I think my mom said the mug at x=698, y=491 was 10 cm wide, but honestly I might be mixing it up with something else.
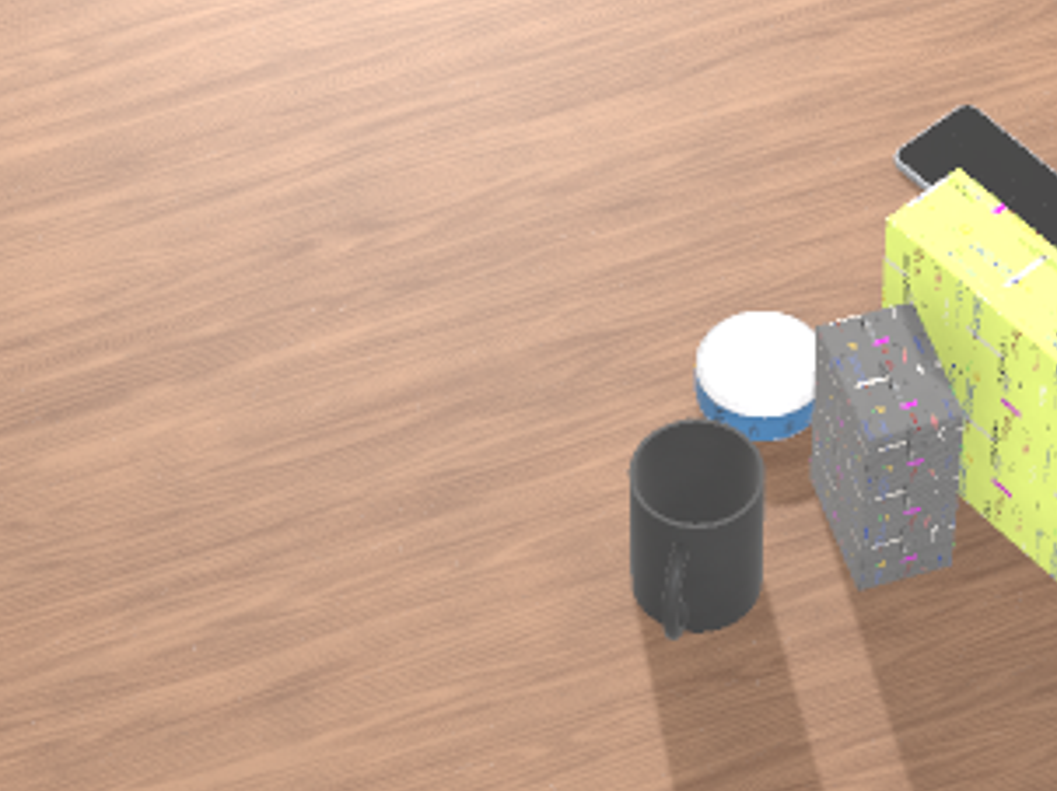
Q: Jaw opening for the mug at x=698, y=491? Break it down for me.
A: Distance from the camera ≈ 261.5 cm
Edge pixels: (631, 530), (761, 530)
Apparent size = 761 - 631 = 130 px
Focal length ≈ 4330 px
Real size = distance from the camera × apparent size / focal length = 261.5 × 130 / 4330 = 7.9 cm
